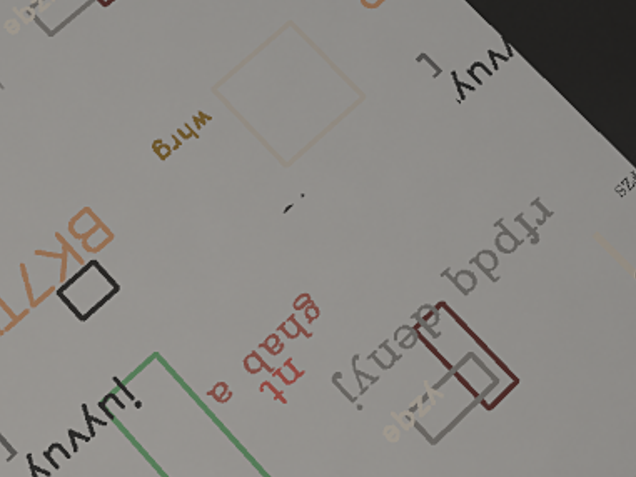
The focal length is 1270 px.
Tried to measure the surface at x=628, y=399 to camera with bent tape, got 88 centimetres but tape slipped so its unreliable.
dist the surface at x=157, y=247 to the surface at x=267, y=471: 5.8 centimetres.
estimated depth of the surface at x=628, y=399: 29.4 centimetres.
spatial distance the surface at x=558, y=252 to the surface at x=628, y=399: 3.8 centimetres.
